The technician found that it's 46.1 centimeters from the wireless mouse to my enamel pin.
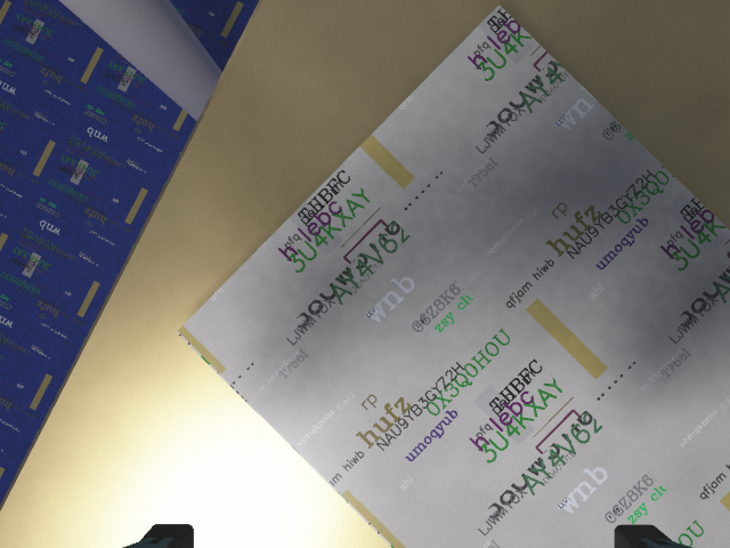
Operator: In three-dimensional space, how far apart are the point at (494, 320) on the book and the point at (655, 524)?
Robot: roughly 9.2 centimeters
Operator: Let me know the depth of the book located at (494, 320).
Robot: roughly 19.9 centimeters
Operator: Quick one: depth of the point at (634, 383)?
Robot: roughly 19.9 centimeters
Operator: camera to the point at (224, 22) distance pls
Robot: roughly 105.6 centimeters
